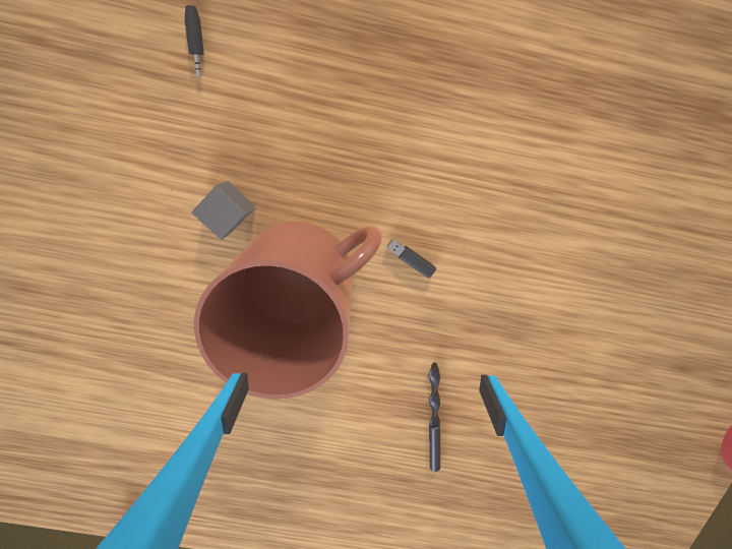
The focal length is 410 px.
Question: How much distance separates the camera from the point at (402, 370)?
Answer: 366 mm

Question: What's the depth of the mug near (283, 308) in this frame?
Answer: 341 mm

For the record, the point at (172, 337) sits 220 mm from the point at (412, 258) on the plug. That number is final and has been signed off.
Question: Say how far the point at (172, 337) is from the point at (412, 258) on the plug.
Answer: 220 mm

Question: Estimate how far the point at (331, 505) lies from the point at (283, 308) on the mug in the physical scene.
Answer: 228 mm

